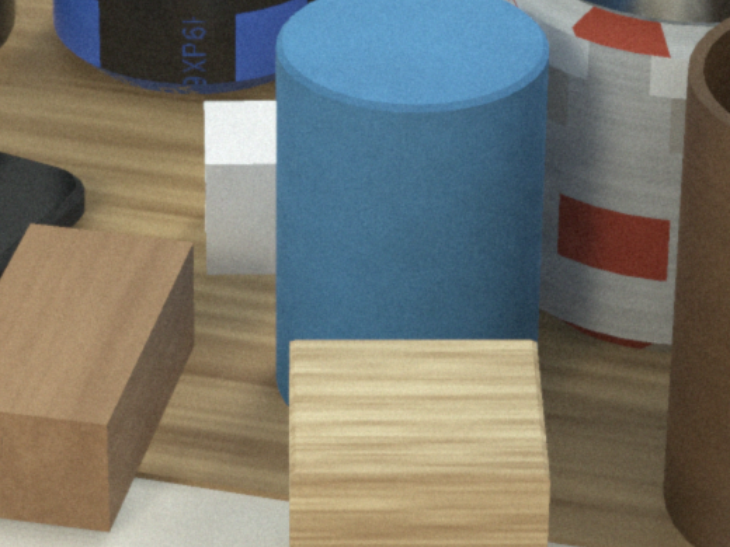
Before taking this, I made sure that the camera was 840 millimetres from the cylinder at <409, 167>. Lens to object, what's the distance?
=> 840 millimetres
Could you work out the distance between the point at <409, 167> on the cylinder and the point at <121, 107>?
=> approx. 179 millimetres
